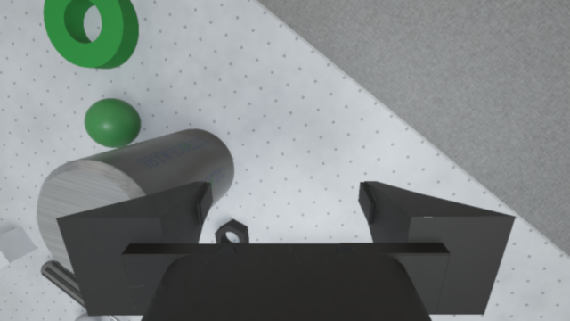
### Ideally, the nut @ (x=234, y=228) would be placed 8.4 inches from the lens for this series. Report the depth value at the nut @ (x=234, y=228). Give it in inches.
10.1 inches

